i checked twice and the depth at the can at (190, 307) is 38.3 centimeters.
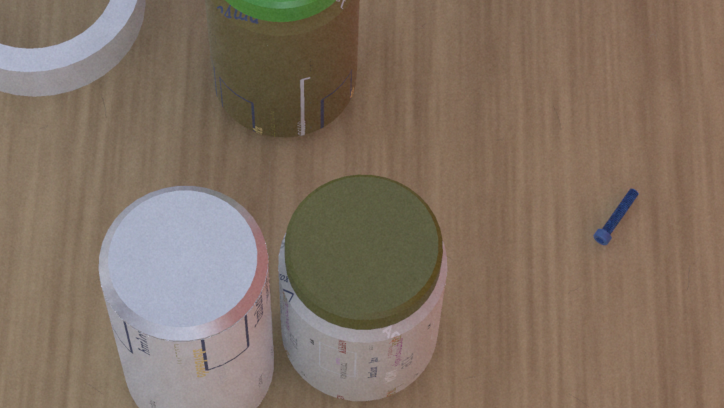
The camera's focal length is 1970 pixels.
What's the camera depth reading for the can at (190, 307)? 38.3 centimeters
